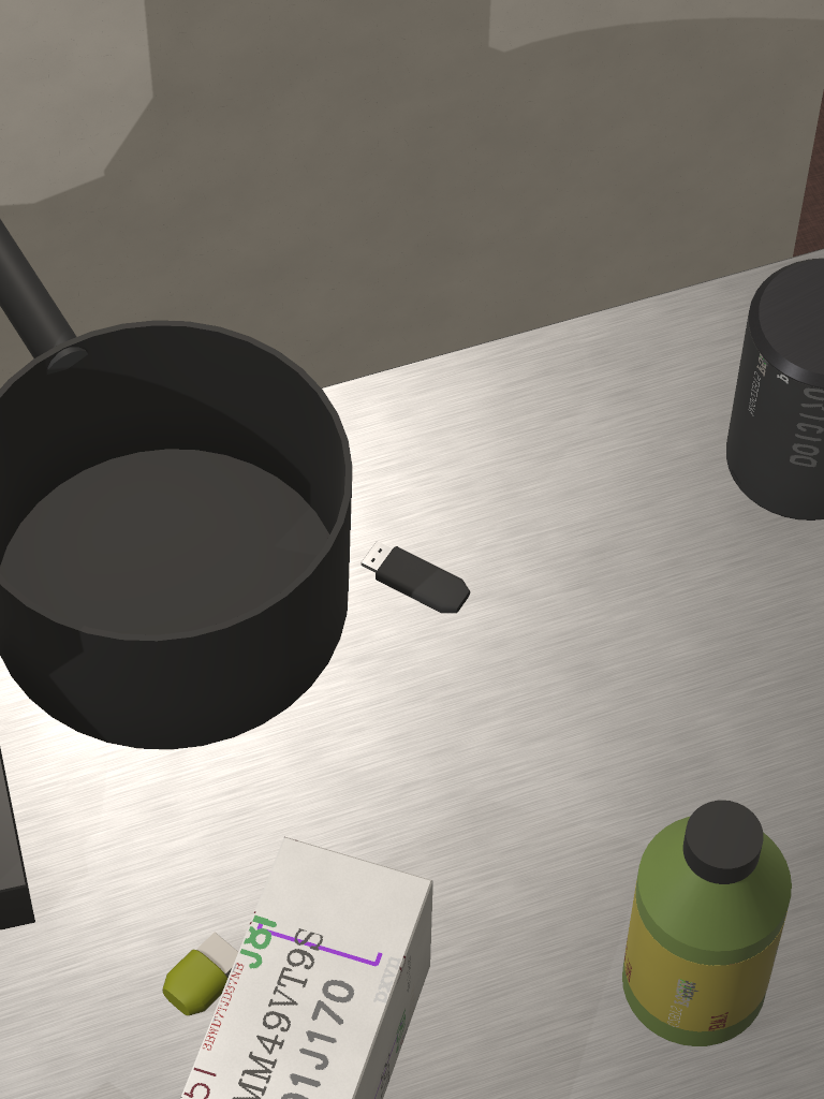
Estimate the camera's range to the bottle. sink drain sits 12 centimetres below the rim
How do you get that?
Real size ≈ 6.0 cm
Opposite edges: (634, 904), (779, 941)
Size in pixels = √((779 − 634)² + (941 − 904)²) = 150 px
Focal length ≈ 2890 px
Distance from the camera = focal length × real size ÷ size in pixels = 2890 × 6.0 ÷ 150 = 115.6 cm
